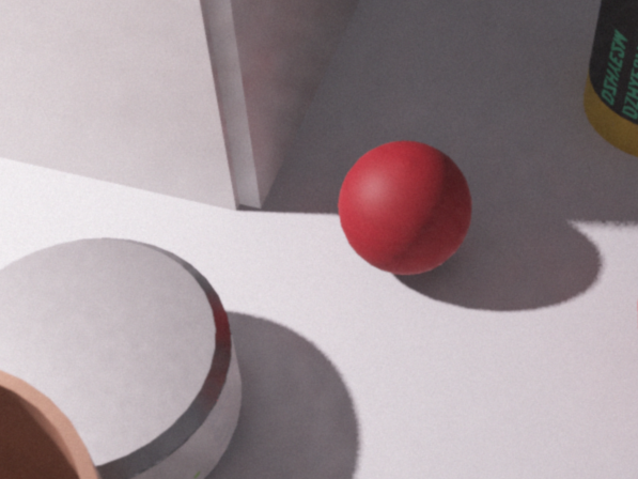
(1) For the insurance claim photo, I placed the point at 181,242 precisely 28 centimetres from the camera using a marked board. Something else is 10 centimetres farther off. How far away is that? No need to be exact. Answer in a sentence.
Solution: It works out to 38 centimetres.
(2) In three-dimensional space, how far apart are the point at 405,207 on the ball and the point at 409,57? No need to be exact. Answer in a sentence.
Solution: I get 9 centimetres.
